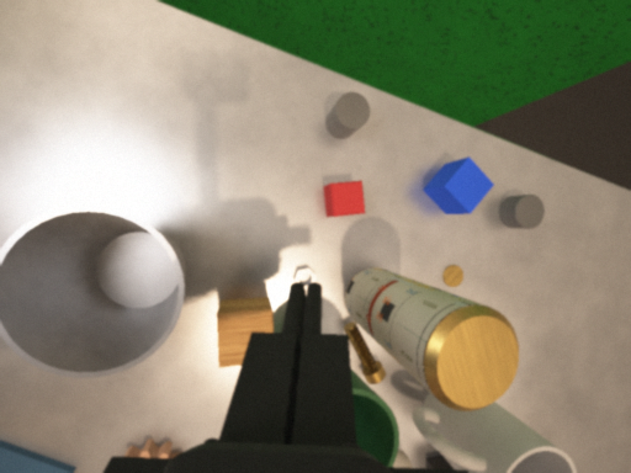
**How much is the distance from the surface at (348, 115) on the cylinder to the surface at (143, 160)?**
15.7 centimeters

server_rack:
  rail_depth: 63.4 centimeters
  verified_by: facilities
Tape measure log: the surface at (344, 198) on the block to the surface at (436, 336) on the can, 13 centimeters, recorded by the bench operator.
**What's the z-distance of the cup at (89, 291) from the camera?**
22.5 centimeters

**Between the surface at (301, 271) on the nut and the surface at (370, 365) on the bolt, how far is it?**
10.2 centimeters

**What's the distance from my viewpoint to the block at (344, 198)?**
25 centimeters

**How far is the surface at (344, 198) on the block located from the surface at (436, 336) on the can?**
13 centimeters

